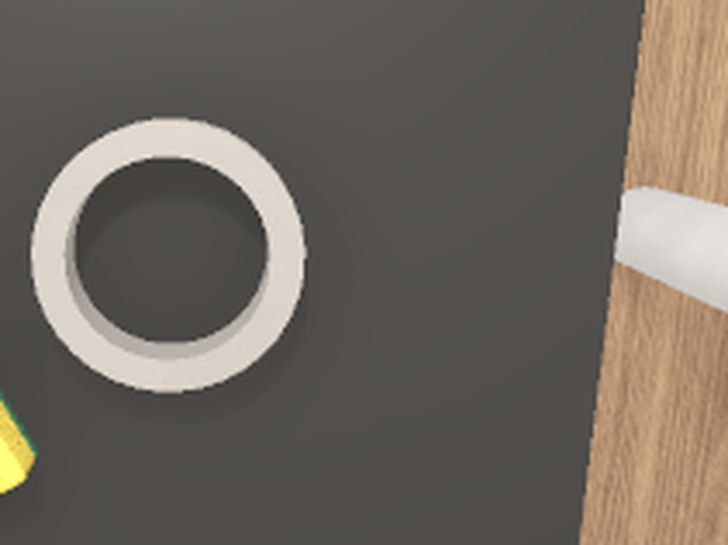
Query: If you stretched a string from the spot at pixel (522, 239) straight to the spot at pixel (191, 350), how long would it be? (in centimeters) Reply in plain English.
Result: Close to 13.1 centimetres.
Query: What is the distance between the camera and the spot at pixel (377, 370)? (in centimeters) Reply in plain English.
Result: The camera is 41.1 centimetres from the spot at pixel (377, 370).
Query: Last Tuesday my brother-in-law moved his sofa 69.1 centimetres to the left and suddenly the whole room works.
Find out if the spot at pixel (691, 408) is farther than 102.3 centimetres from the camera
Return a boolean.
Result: true
